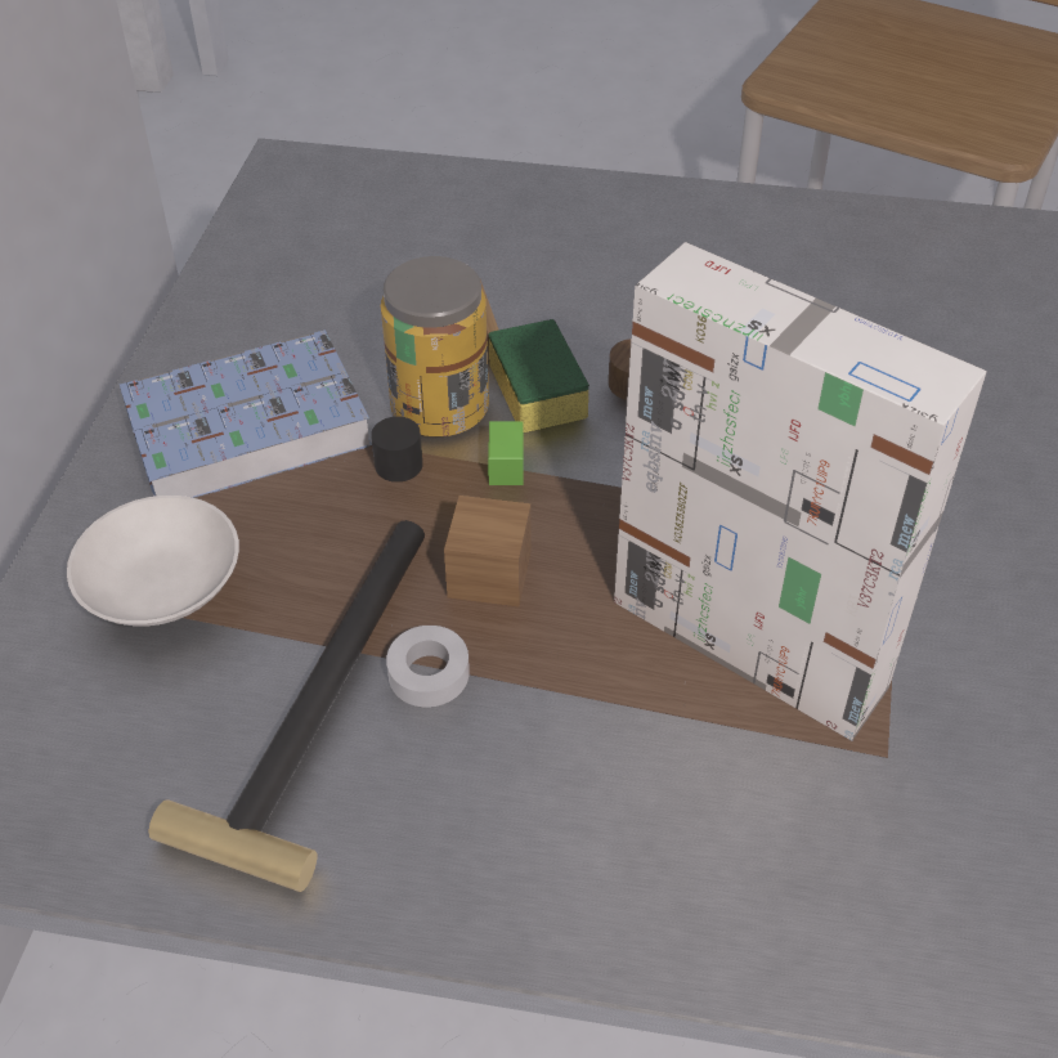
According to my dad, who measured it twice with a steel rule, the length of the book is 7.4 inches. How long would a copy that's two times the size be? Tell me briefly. That comes to 14.8 inches.
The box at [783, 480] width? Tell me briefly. The true width of the box at [783, 480] is 8.4 inches.
